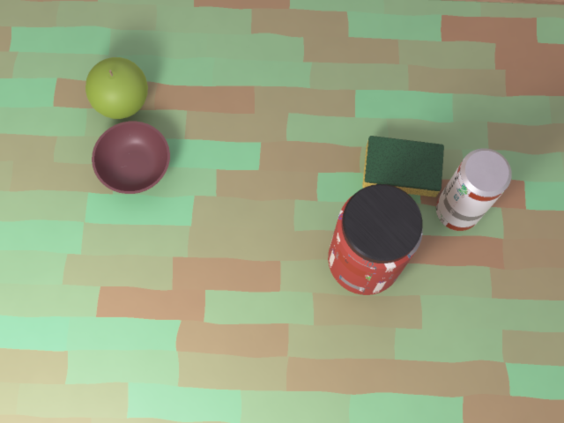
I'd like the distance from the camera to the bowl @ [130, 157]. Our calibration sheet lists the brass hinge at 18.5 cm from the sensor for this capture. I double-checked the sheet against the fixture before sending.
roughly 97.6 cm

